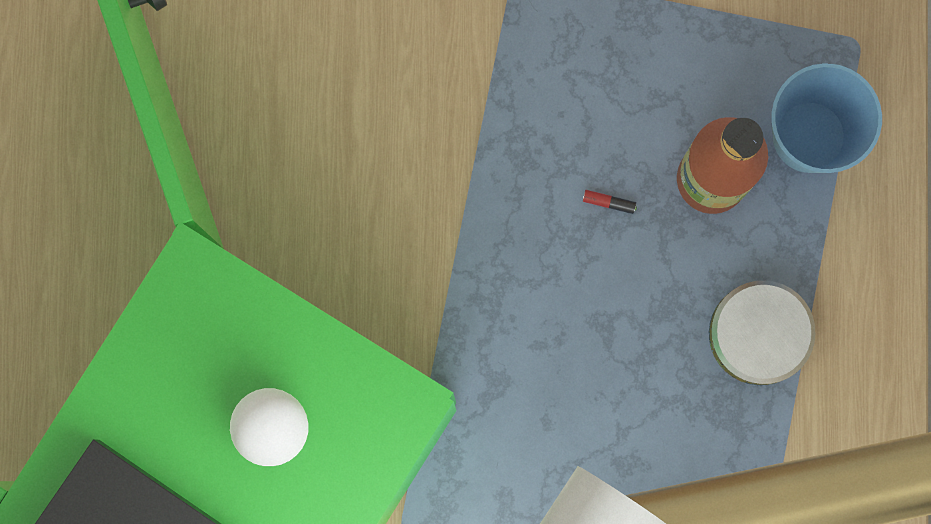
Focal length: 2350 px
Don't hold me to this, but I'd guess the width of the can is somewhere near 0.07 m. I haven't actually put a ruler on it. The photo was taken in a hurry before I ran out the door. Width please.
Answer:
Approximately 0.09 m.
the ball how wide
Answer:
Approximately 0.06 m.
